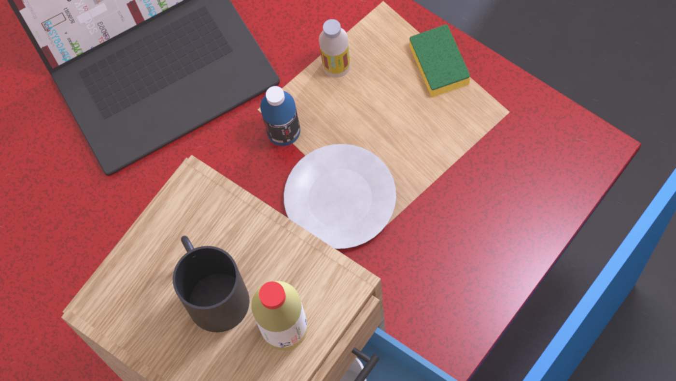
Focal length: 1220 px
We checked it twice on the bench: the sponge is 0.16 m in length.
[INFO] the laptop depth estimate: 2.98 m
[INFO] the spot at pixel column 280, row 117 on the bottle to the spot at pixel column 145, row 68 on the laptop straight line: 0.42 m
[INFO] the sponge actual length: 0.16 m
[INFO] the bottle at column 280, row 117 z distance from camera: 2.76 m
